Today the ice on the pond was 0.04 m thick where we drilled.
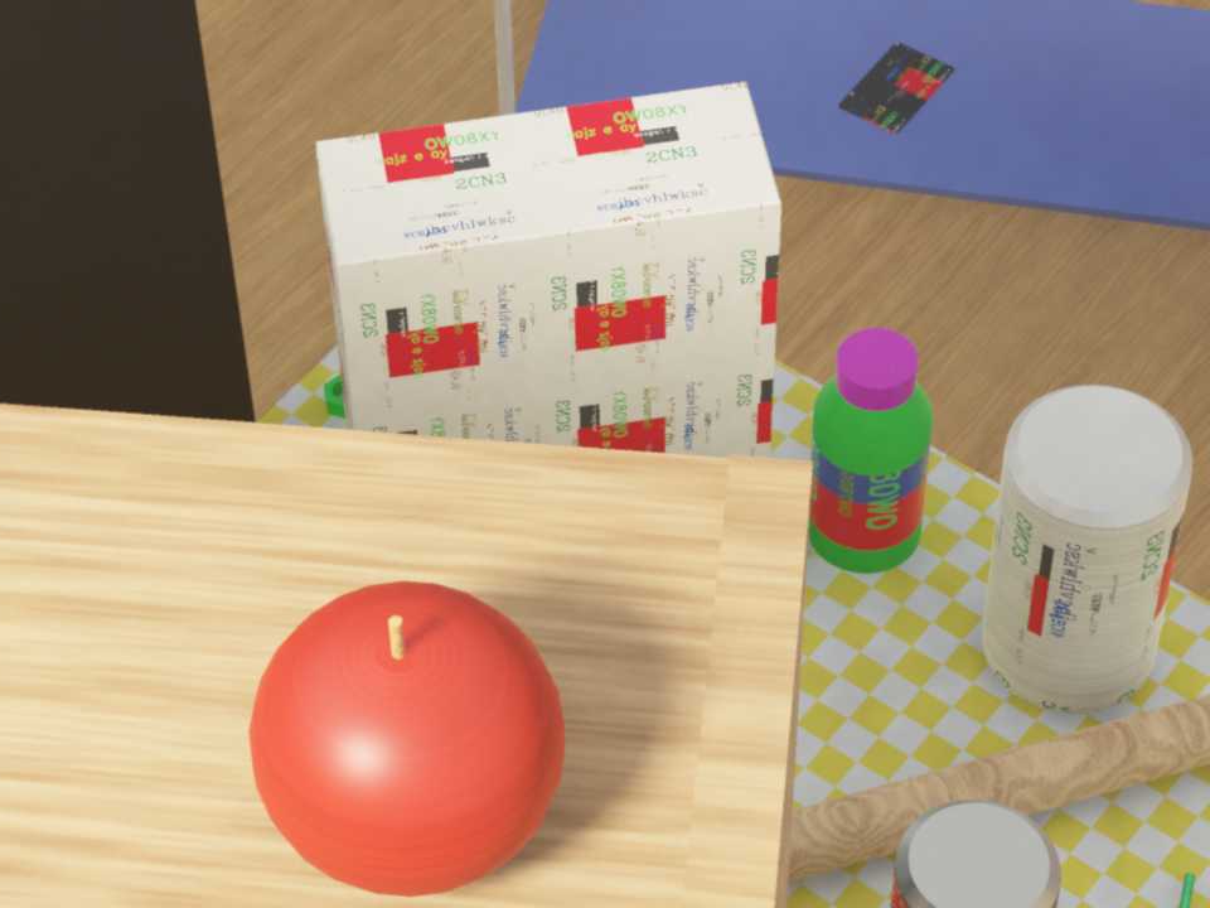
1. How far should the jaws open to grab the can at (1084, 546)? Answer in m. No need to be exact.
0.06 m
